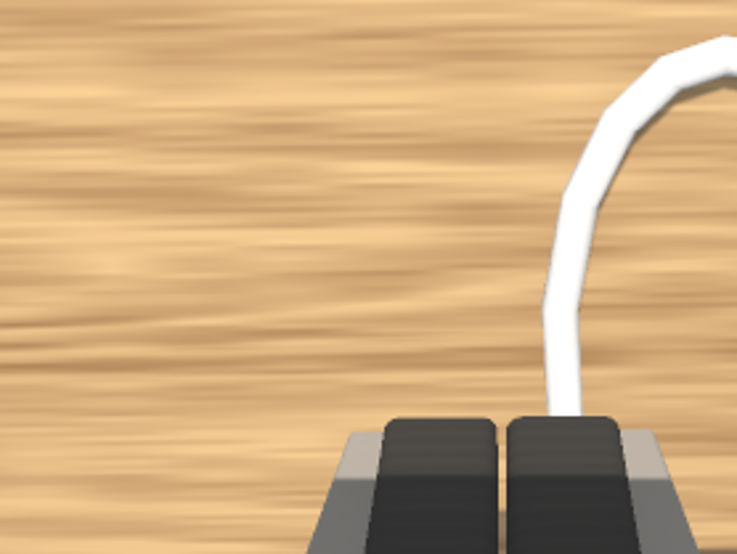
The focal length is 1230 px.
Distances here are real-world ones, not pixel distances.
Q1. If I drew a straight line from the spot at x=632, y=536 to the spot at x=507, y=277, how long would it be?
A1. roughly 8.5 centimetres

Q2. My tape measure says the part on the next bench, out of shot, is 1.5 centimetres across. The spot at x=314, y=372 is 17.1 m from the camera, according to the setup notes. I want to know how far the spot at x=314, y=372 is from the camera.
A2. Roughly 17.1 centimetres. The 17.1 m figure must have the wrong number or unit.

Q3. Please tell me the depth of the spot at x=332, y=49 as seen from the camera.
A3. roughly 15.3 centimetres

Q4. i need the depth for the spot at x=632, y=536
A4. roughly 7.9 centimetres

